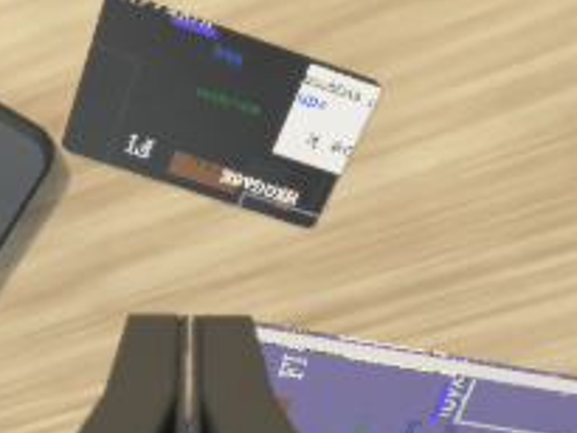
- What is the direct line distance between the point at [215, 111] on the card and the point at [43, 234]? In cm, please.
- That's roughly 7.3 cm.
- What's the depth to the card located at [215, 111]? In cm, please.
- Looks like 21.9 cm.
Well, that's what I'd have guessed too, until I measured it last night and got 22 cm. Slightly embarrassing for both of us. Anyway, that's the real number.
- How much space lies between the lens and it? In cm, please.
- From what you told me, 22 cm.
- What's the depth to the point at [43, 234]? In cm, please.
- Depth: 23.7 cm.
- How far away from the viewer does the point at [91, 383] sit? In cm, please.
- 27 cm from the camera.
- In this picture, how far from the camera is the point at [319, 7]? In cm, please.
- 20.8 cm.
